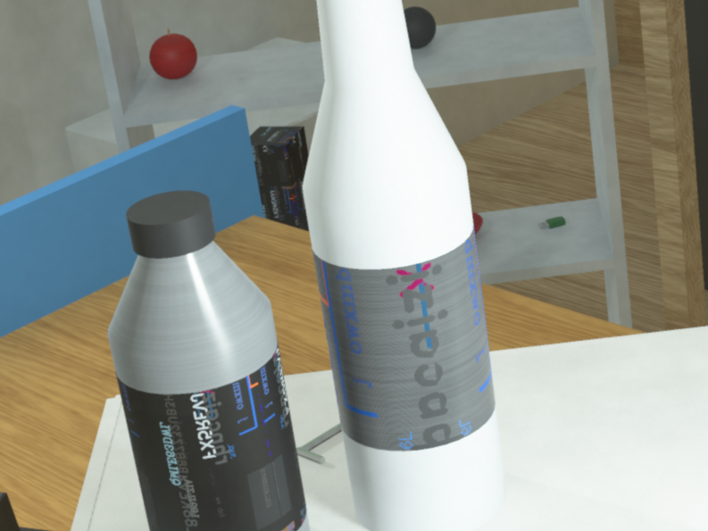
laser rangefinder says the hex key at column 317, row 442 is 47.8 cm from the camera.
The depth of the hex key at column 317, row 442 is 47.8 cm.
